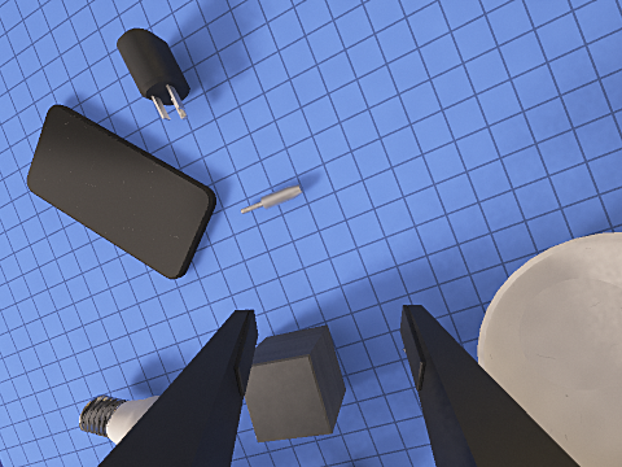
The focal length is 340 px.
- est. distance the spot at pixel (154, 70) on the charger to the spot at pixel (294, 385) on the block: 204mm.
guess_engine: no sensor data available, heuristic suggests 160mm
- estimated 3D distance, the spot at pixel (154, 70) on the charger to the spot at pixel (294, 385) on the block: 204mm.
